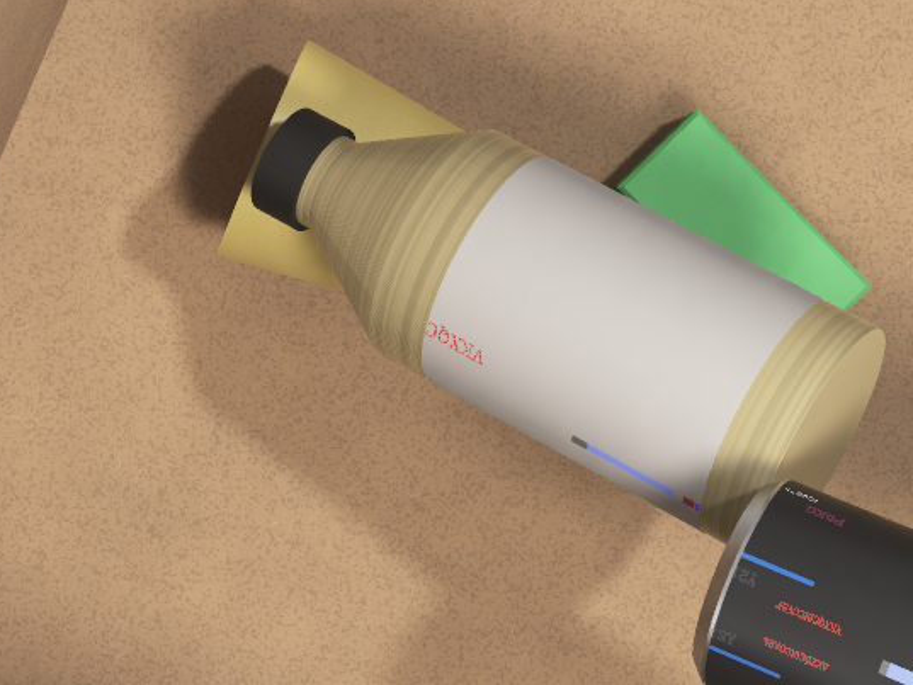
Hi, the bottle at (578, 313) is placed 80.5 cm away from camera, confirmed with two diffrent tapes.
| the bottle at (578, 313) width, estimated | 6.1 cm |
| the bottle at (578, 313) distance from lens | 80.5 cm |
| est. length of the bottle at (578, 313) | 15.8 cm |
